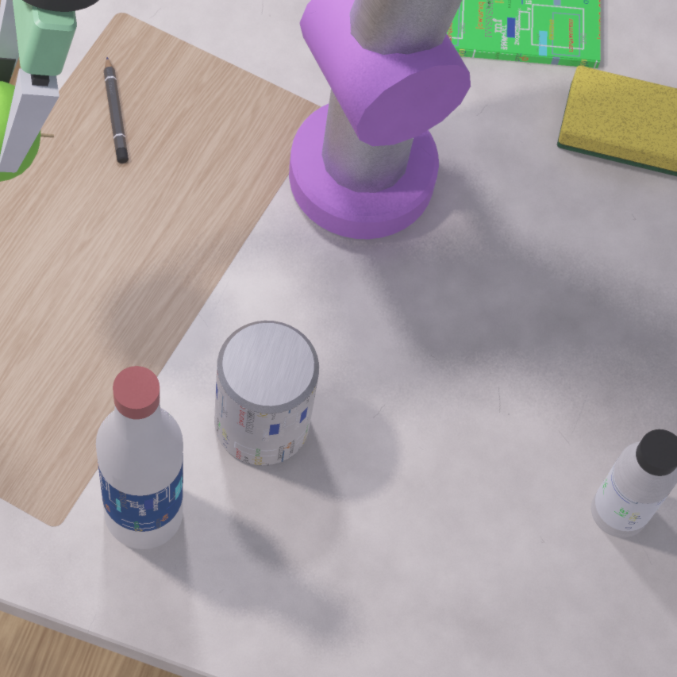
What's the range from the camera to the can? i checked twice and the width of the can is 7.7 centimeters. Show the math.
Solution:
Real size = 7.7 cm (as stated)
Endpoints: (216, 390), (314, 395)
Size in pixels = √((314 − 216)² + (395 − 390)²) = 98 px
Focal length ≈ 1670 px
Depth = focal length × real size / size in pixels = 1670 × 7.7 / 98 = 131.2 cm
